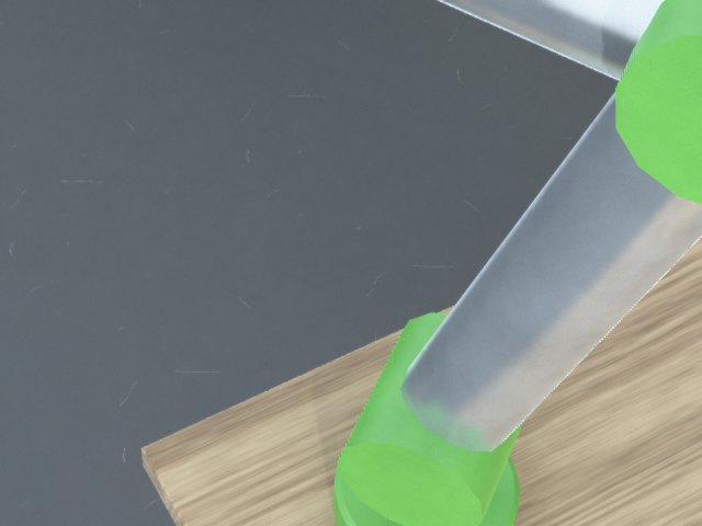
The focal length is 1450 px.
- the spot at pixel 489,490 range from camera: 88.7 cm.
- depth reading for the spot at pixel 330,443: 104.2 cm.
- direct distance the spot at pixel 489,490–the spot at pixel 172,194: 142 cm.
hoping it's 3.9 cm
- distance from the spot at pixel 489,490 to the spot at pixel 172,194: 142 cm.
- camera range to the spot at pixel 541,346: 75.8 cm.
